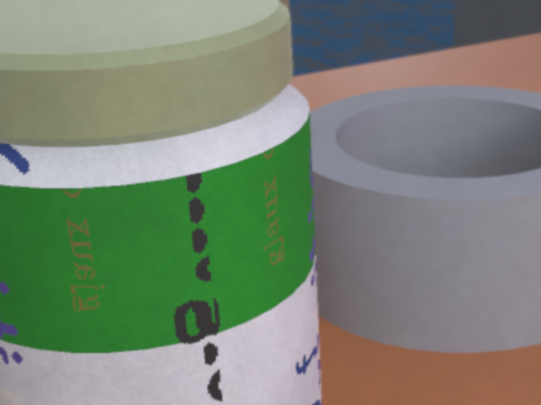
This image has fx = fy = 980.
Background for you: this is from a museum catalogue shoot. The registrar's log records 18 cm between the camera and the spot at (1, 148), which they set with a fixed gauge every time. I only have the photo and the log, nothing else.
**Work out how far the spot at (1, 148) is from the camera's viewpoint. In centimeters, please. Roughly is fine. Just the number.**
18

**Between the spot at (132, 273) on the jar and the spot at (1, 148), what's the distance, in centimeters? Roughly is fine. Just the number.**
3

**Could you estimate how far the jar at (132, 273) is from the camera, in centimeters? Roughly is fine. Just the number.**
18

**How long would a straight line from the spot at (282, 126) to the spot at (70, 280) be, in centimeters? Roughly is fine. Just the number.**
5

